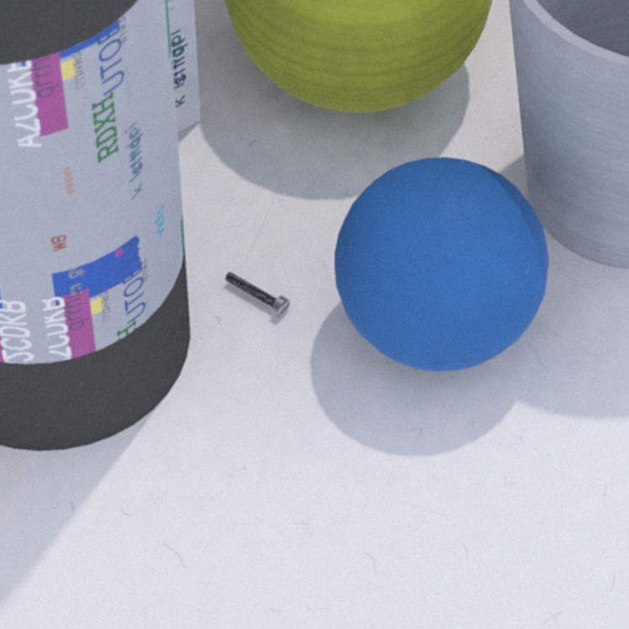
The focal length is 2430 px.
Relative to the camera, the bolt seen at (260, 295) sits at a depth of 667 mm.
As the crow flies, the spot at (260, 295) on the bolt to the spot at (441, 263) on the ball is 71 mm.
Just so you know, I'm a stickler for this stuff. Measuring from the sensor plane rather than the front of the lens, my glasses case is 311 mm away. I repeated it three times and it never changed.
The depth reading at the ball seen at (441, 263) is 615 mm.
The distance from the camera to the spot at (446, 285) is 615 mm.
